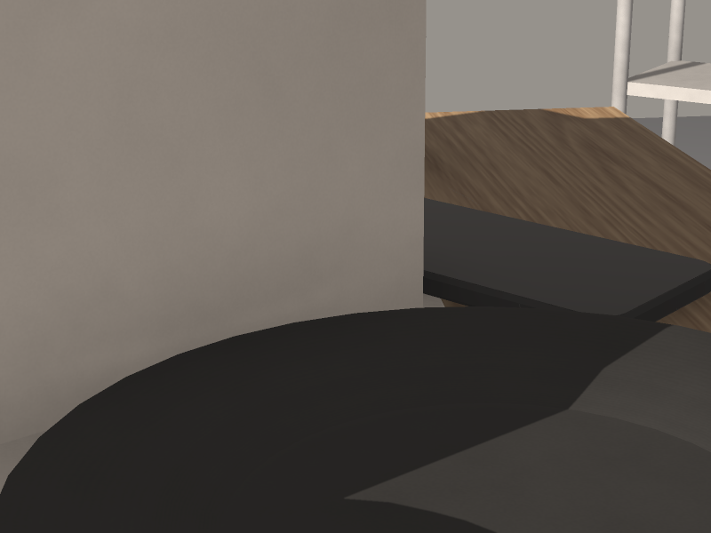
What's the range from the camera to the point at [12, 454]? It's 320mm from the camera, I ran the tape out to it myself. 320mm.
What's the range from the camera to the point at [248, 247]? 359mm.
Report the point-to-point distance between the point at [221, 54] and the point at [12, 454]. 114mm.
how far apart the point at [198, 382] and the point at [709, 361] 133mm.
